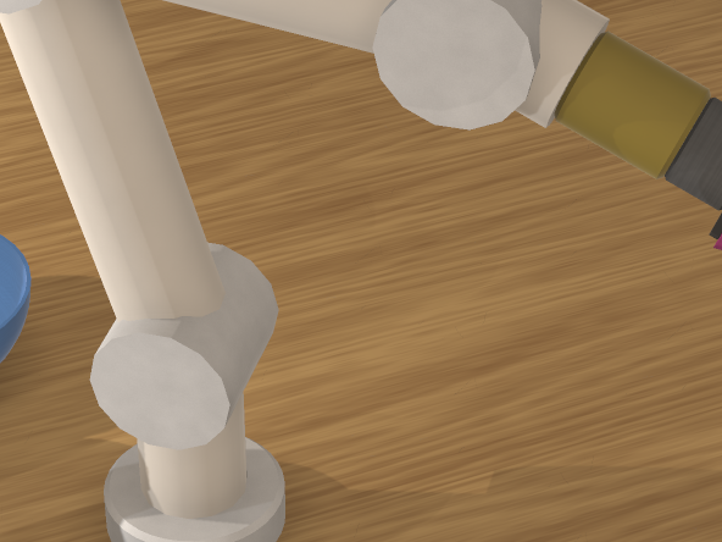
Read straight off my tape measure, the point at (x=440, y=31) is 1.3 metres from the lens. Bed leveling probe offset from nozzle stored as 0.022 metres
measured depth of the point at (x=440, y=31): 1.3 metres
